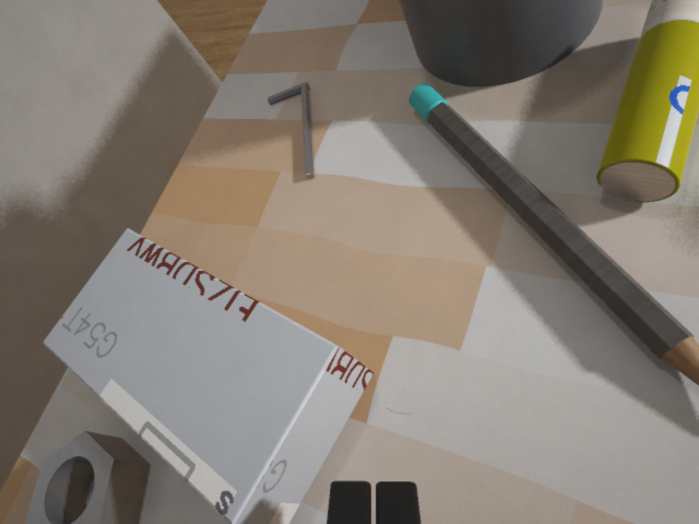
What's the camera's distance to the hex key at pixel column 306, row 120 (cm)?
Seen from the camera, the hex key at pixel column 306, row 120 lies at a depth of 22 cm.

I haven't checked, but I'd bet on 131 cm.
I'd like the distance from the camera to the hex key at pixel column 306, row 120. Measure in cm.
Along the camera's viewing axis, the hex key at pixel column 306, row 120 is 22 cm out.

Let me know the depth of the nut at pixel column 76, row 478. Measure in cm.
The depth of the nut at pixel column 76, row 478 is 17 cm.

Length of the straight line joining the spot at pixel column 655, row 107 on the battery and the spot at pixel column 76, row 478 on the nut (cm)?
From the spot at pixel column 655, row 107 on the battery to the spot at pixel column 76, row 478 on the nut it is 22 cm.

